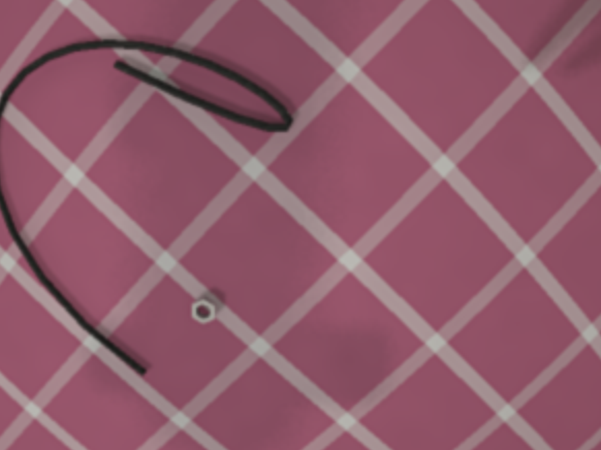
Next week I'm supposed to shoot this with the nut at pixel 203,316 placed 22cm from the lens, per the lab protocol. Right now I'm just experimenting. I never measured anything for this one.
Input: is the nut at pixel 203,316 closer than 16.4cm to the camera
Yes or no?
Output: No.
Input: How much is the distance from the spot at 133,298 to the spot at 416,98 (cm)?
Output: 14.8cm.
